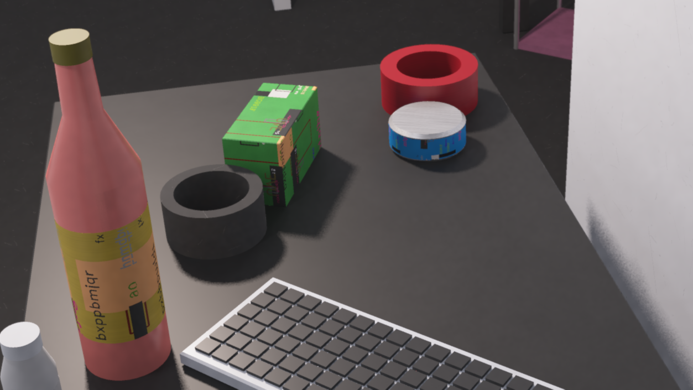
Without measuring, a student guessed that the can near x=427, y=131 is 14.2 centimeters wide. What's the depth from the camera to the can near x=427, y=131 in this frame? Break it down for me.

True size ≈ 8.3 cm
Opposite edges: (389, 131), (465, 131)
Apparent size = 465 - 389 = 76 px
Focal length ≈ 1170 px
Depth = focal length × true size / apparent size = 1170 × 8.3 / 76 = 127.8 cm
